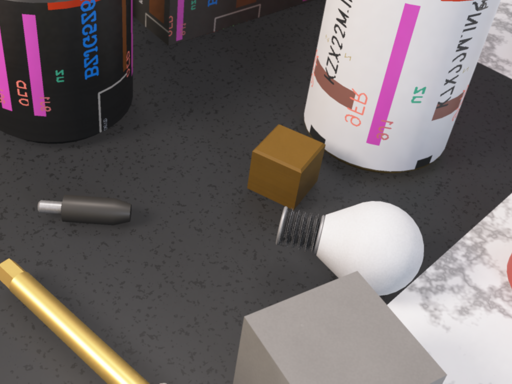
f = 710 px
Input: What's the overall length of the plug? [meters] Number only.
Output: 0.04
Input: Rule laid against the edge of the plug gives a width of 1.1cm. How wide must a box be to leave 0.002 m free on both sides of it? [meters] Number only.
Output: 0.015
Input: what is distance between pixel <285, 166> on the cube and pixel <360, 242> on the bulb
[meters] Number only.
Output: 0.055
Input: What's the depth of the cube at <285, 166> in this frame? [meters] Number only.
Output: 0.301
